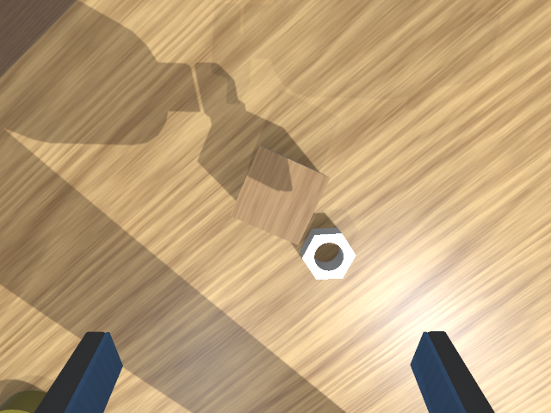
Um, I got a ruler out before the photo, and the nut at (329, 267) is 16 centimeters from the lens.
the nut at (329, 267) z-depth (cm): 16
